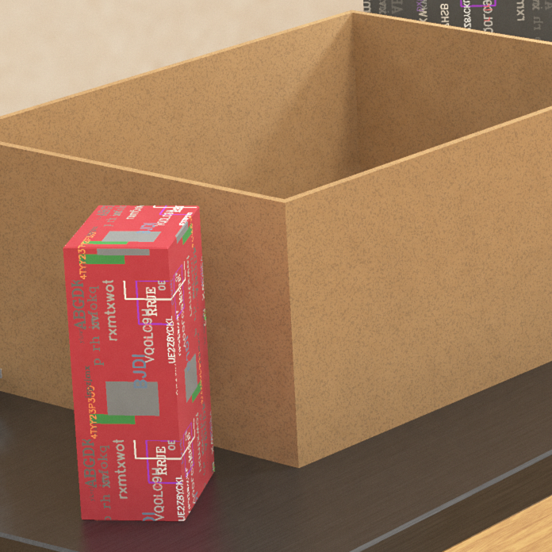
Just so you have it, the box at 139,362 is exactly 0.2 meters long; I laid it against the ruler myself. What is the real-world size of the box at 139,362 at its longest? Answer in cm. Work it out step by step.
Actual size = 20.0 cm (given)
Answer: 20.0 cm
